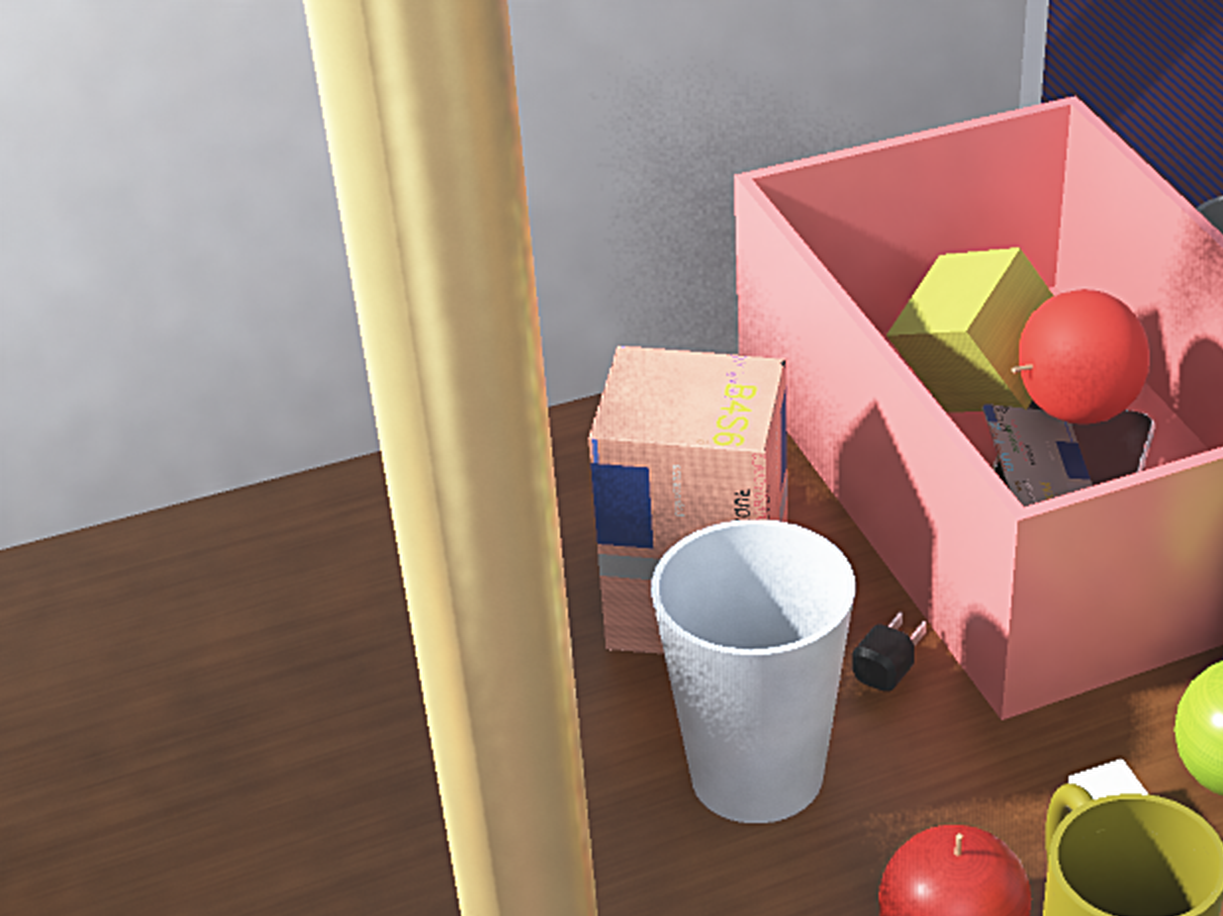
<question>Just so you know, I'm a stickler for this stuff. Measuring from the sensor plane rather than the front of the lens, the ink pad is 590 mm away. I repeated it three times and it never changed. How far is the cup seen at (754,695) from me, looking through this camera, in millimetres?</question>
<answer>It's about 935 mm away.</answer>
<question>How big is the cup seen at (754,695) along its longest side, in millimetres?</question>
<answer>It's about 129 mm long.</answer>
